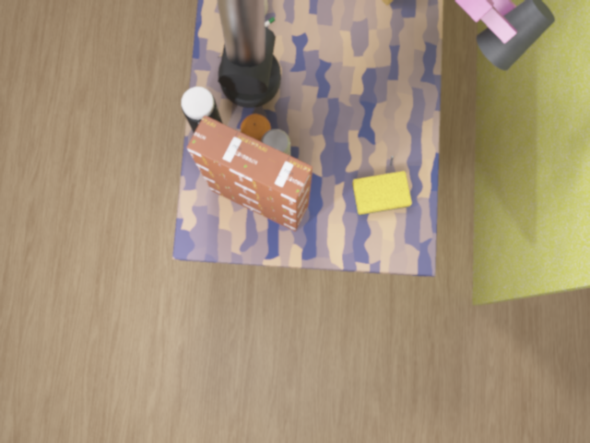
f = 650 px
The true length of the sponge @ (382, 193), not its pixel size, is 106 mm.
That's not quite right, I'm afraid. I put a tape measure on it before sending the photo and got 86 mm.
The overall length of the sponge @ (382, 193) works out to 86 mm.
